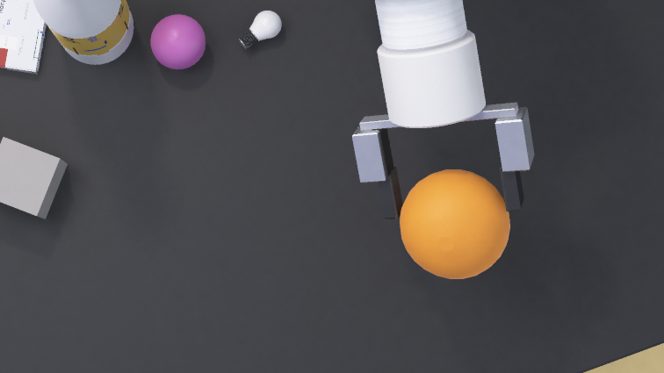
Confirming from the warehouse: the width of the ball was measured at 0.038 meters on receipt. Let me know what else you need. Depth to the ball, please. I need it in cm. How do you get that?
Real span = 3.8 cm (from the question)
Edges: (150, 41), (205, 41)
Span in the image = 205 - 150 = 55 px
Focal length ≈ 1410 px
Depth = focal length × real span / span in the image = 1410 × 3.8 / 55 = 97.4 cm
